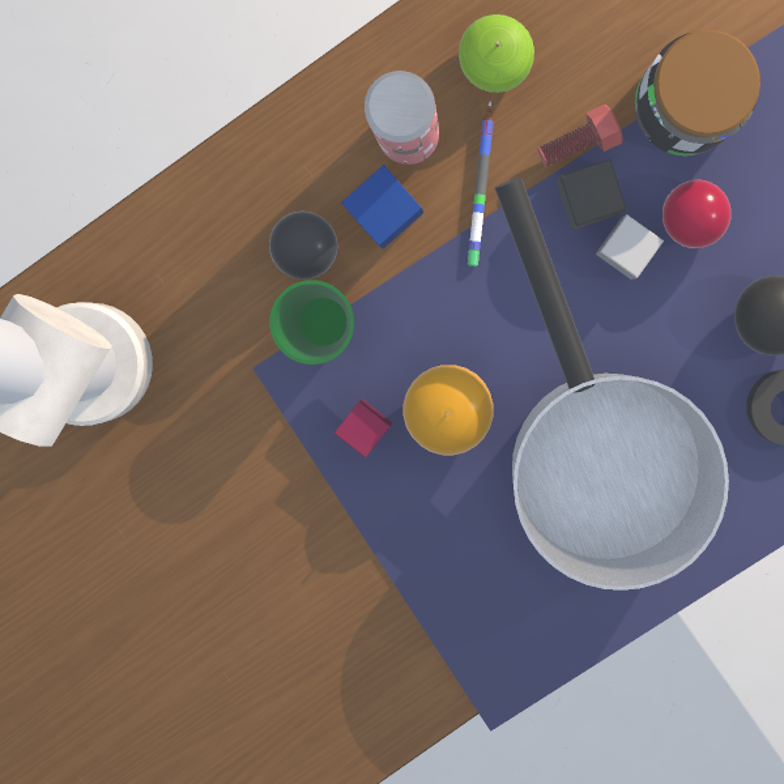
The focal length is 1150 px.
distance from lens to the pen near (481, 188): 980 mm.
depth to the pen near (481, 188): 980 mm
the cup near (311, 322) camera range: 990 mm
